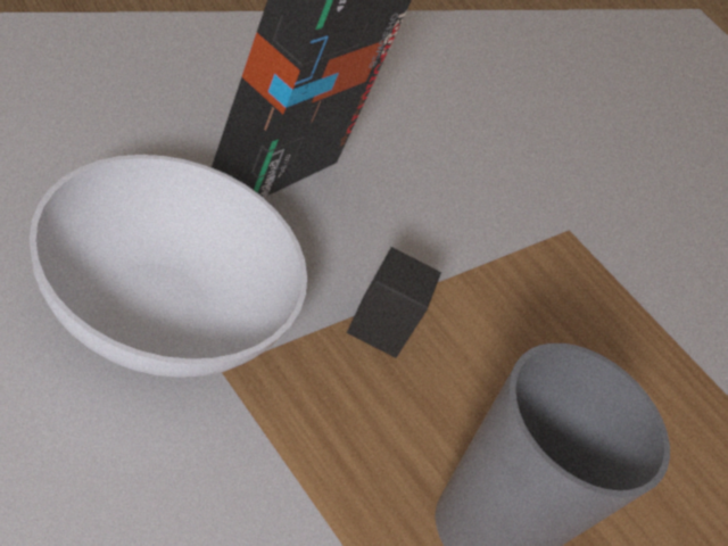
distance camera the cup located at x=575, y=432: 478 millimetres
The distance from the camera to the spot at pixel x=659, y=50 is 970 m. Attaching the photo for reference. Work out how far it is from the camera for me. Roughly 970 millimetres. The 970 m figure must have the wrong number or unit.
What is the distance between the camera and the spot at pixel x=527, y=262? 662 millimetres
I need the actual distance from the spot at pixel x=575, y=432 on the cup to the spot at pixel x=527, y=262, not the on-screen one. 204 millimetres
